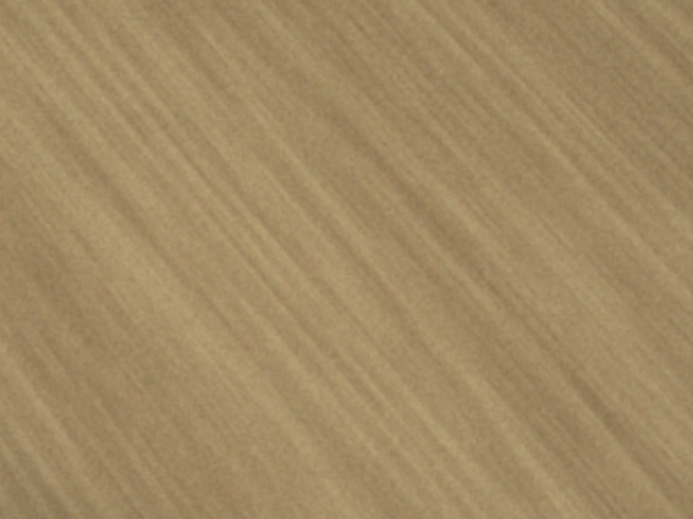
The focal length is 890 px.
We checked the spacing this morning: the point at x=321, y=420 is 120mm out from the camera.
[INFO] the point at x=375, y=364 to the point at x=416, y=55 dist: 46mm
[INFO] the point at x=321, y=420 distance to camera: 120mm
